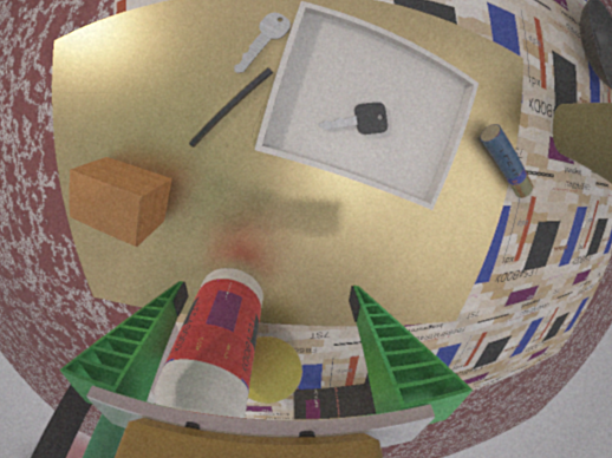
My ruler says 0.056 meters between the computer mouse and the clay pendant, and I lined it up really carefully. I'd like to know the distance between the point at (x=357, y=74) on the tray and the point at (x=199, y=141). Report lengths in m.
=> 0.116
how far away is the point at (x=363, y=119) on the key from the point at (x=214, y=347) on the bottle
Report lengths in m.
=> 0.169
